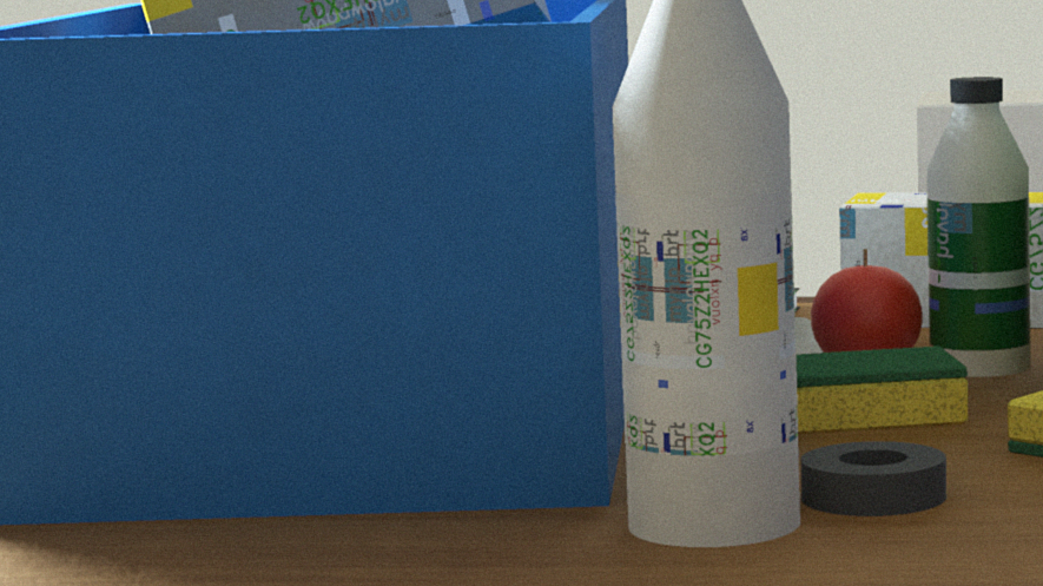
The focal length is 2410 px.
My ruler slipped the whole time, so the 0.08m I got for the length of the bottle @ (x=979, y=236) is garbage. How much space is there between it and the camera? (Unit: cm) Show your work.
Physical size ≈ 17.0 cm
Edge pixels: (975, 77), (980, 376)
Size in the image = sqrt((980 - 975)^2 + (376 - 77)^2) = 299 px
Distance = focal length * physical size / size in the image = 2410 * 17.0 / 299 = 137.0 cm
